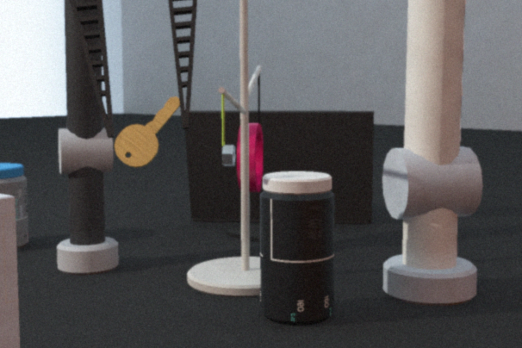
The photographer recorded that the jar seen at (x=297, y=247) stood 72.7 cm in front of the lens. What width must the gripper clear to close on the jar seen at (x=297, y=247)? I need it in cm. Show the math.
Distance = 72.7 cm (given)
Endpoints: (260, 248), (333, 248)
Size in the image = 333 - 260 = 73 px
Focal length ≈ 730 px
Actual size = distance × size in the image / focal length = 72.7 × 73 / 730 = 7.3 cm
